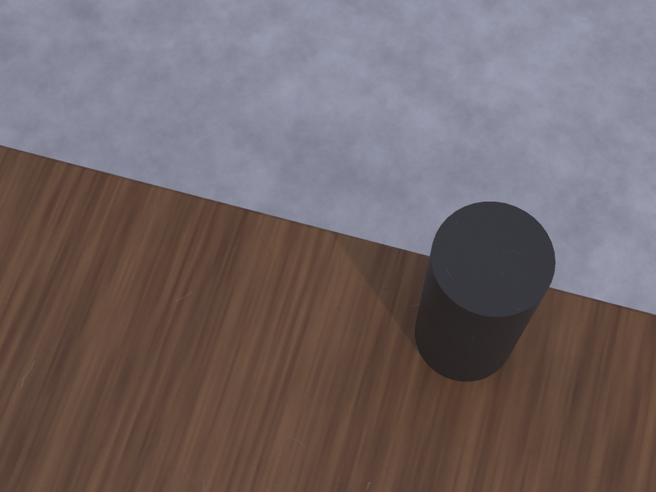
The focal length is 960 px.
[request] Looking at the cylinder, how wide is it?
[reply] 41 millimetres.
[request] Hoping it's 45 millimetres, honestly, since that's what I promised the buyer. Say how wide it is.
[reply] 41 millimetres.
